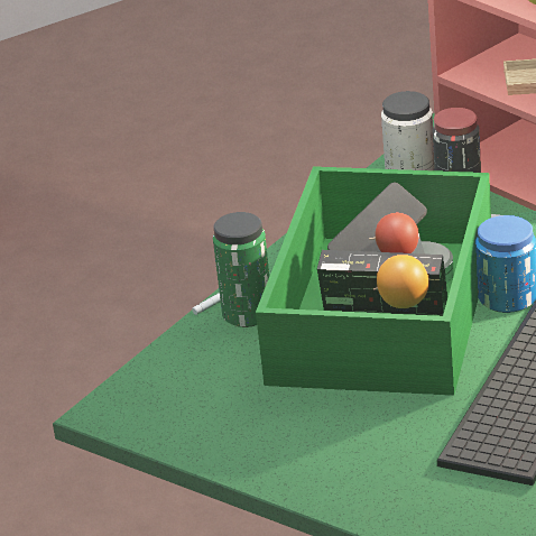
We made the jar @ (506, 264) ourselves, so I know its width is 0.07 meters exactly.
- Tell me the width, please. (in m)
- 0.07 meters
